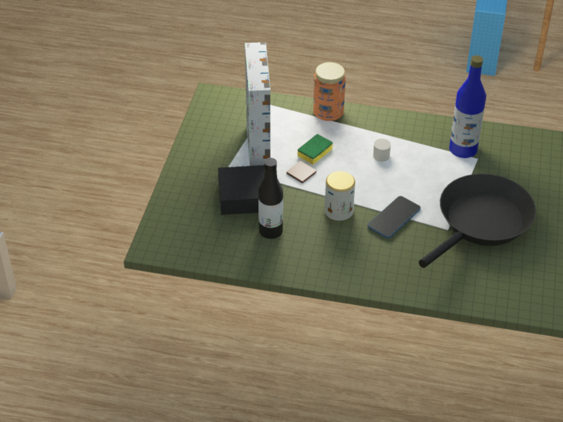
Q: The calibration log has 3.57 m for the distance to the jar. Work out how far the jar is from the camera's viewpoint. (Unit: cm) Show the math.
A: Depth = 357.0 cm (given)
Answer: 357.0 cm
